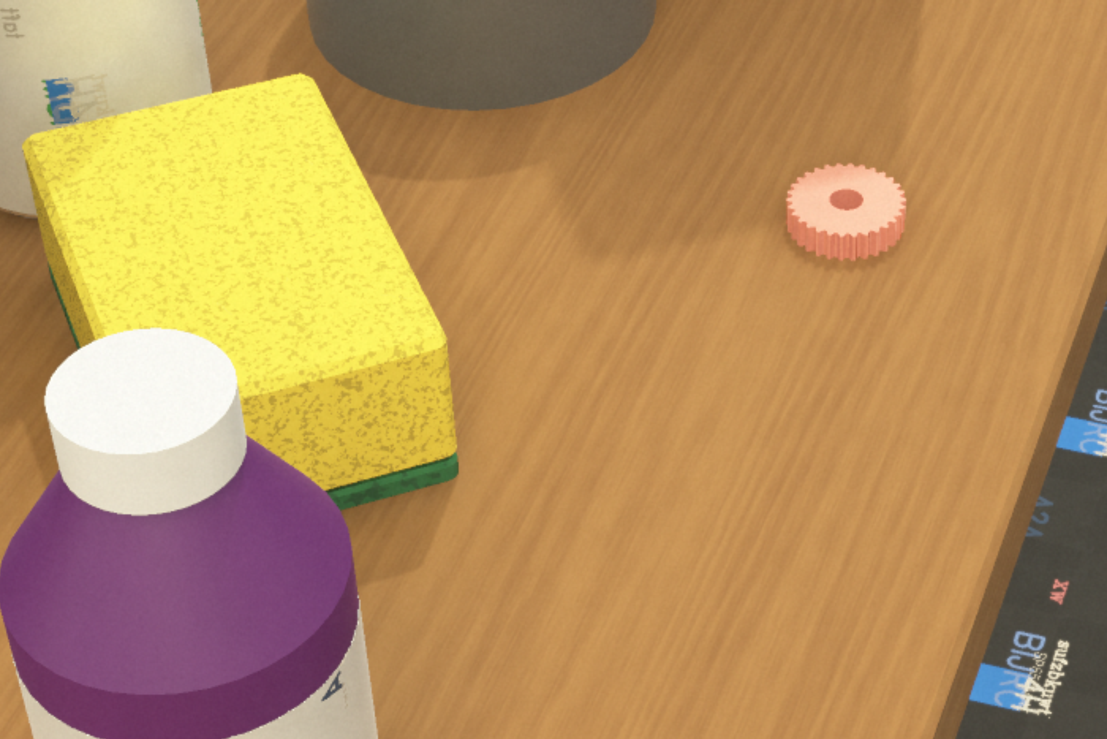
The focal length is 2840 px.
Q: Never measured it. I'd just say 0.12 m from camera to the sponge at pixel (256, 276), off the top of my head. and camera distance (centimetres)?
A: Roughly 60.7 cm.
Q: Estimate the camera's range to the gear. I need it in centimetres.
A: Roughly 67.8 cm.
